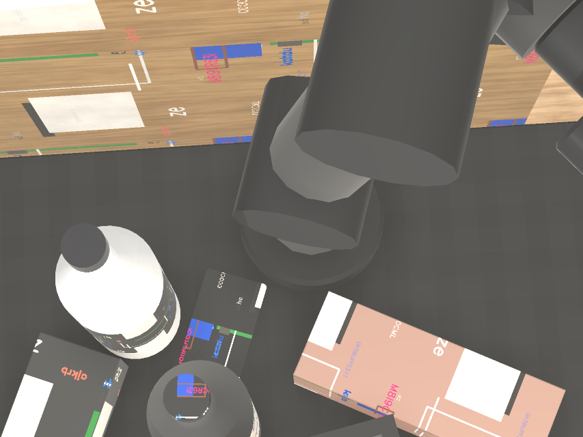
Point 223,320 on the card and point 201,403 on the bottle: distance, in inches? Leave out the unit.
12.4
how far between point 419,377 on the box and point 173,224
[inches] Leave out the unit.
10.2
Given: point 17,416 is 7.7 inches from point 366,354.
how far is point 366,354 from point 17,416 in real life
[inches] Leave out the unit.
7.7
